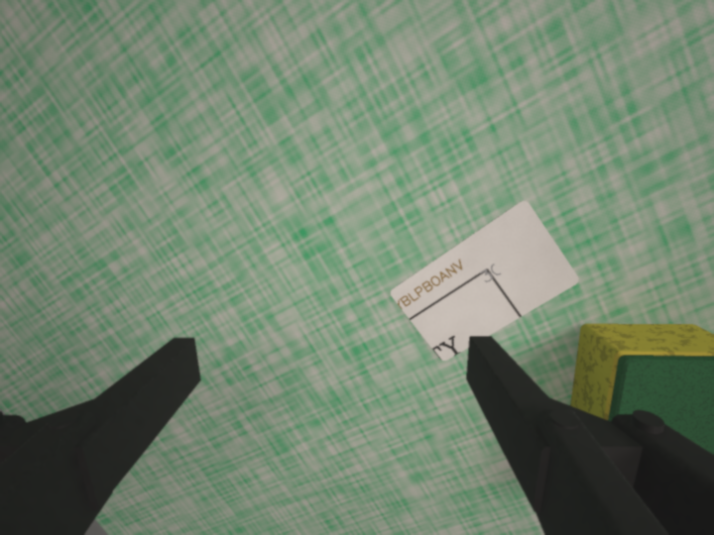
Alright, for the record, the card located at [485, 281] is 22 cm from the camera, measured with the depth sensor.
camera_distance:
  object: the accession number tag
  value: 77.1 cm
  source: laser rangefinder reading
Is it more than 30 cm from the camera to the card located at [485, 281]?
no
